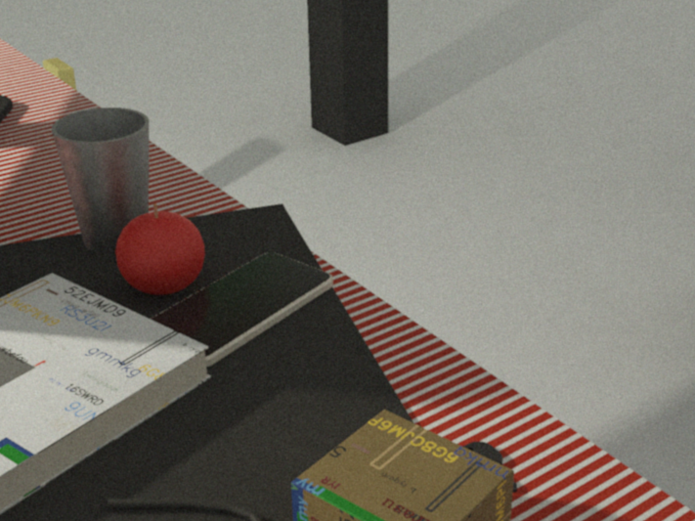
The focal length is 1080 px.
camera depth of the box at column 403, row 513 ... 0.533 metres
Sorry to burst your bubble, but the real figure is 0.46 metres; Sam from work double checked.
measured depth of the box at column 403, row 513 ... 0.46 metres
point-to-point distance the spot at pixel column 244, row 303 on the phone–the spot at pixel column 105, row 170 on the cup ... 0.132 metres
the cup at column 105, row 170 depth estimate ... 0.713 metres
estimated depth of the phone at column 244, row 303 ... 0.677 metres
